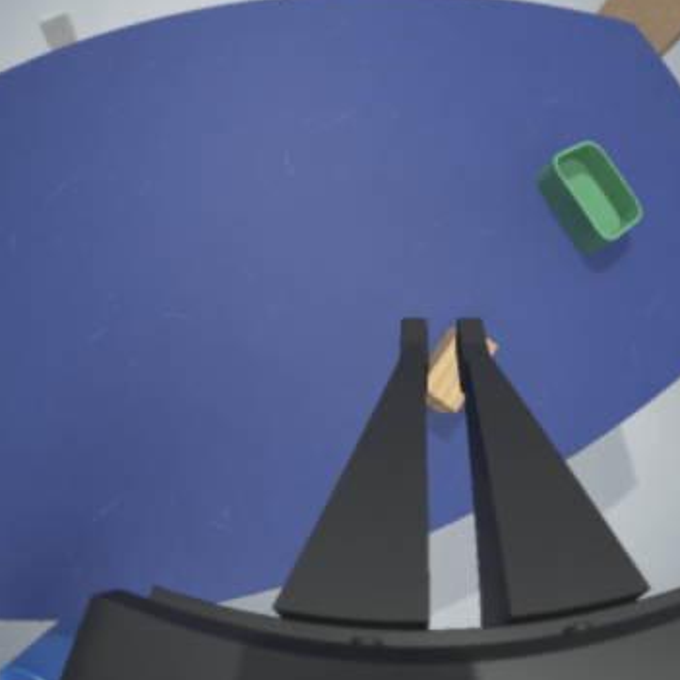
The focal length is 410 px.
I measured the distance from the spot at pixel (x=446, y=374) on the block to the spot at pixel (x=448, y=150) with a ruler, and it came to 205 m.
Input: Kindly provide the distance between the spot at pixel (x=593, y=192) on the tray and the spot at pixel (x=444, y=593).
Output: 1073 millimeters.
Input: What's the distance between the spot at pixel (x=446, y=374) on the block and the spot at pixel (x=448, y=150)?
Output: I think there's been a mix-up: it looks like 205 millimeters, not 205 m.
